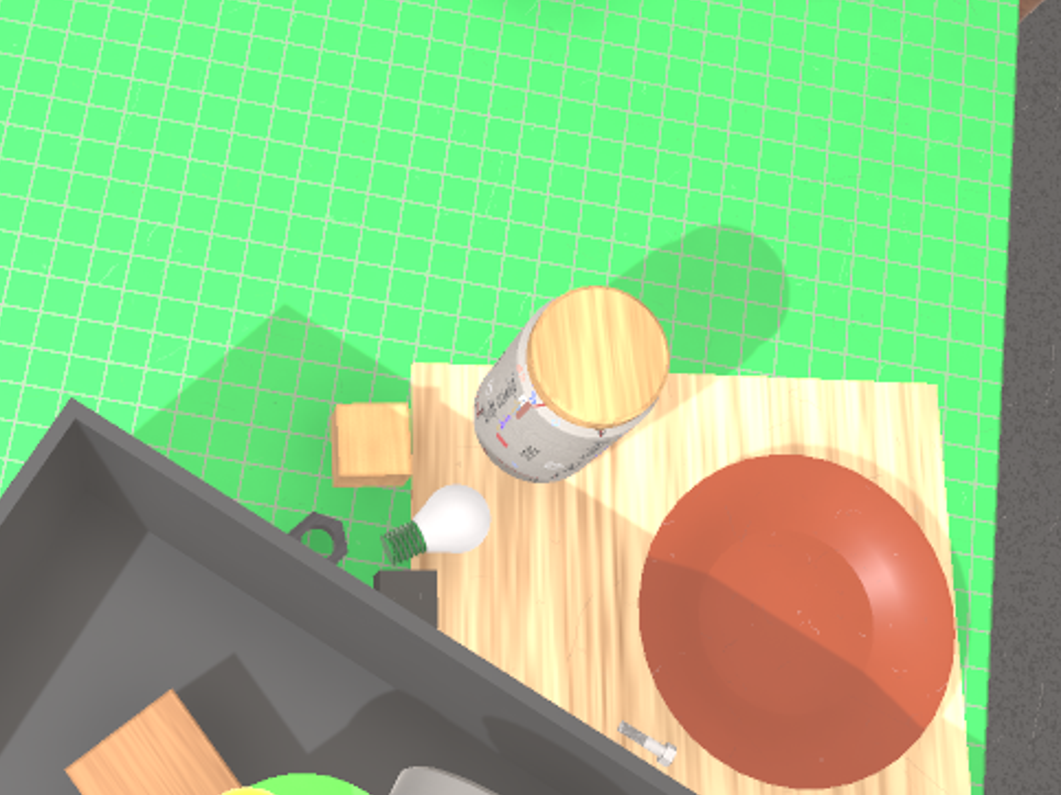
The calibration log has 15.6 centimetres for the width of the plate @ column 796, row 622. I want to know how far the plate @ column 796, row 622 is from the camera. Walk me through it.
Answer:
Physical span: about 15.6 cm (from the question)
Endpoints: (640, 621), (952, 621)
Apparent span = 952 - 640 = 312 px
Focal length: about 1820 px
Depth = focal length * physical span / apparent span = 1820 * 15.6 / 312 = 91.0 cm
